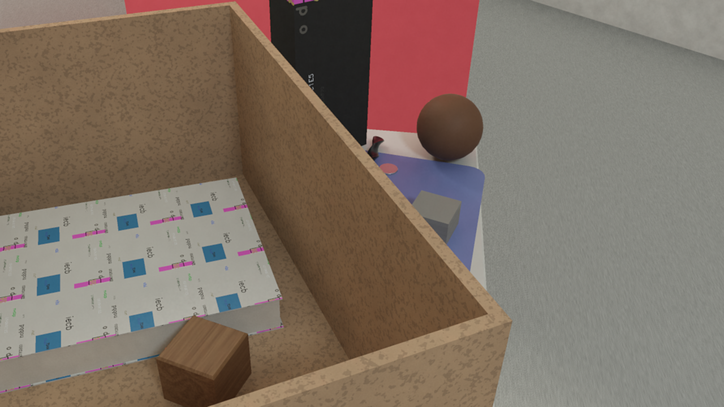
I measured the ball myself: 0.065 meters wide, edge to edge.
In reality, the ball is 0.065 meters wide.
